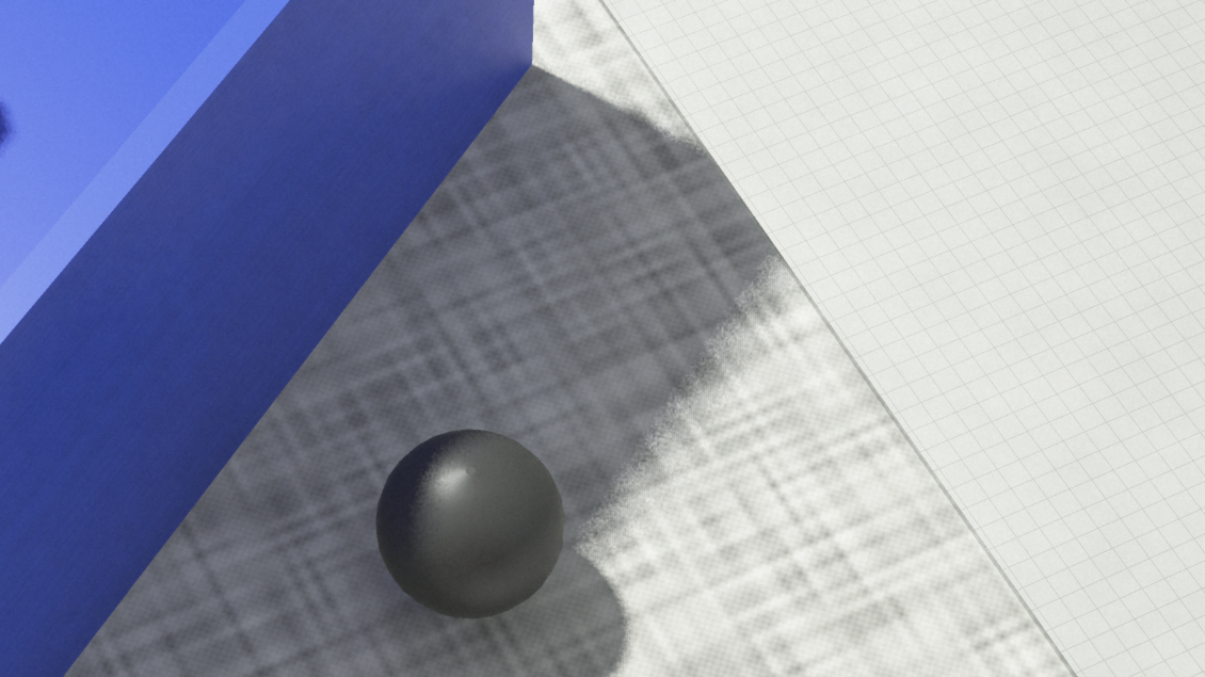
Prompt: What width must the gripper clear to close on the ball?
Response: 4 centimeters.

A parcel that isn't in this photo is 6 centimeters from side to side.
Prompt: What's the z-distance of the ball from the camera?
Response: 63.7 centimeters.

